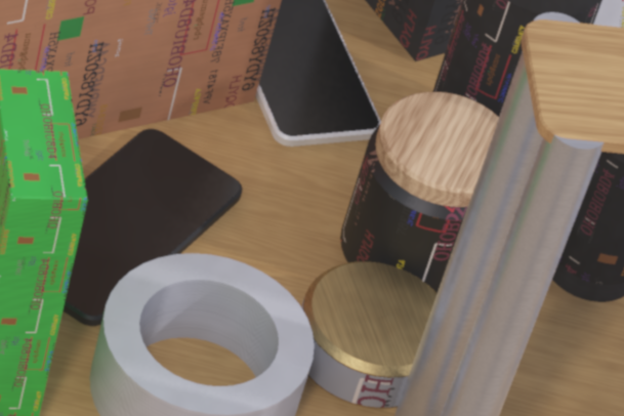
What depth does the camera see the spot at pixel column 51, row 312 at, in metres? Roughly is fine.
1.6 metres
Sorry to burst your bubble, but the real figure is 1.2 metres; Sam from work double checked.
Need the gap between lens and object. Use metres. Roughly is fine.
1.2 metres
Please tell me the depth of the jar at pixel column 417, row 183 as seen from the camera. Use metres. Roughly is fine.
1.3 metres
